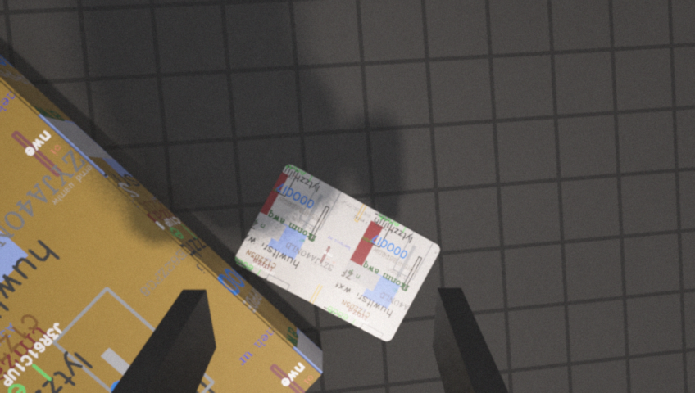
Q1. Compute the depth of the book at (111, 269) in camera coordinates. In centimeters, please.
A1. About 15.8 cm.

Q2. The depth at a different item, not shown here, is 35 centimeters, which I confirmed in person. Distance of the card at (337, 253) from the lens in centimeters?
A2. It's roughly 18.5 cm from the lens.

